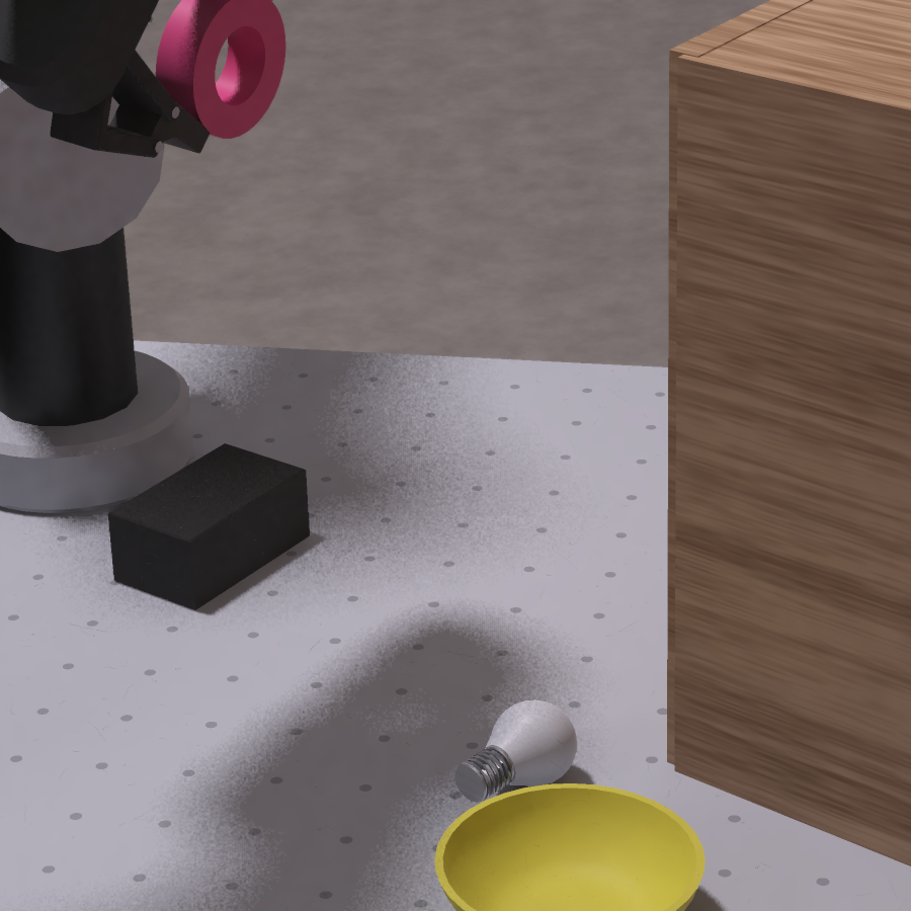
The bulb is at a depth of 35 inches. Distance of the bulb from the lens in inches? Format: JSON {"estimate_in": 35}
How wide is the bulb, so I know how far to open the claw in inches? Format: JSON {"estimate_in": 0.9}
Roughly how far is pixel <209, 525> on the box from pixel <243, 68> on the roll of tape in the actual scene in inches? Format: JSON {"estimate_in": 6.5}
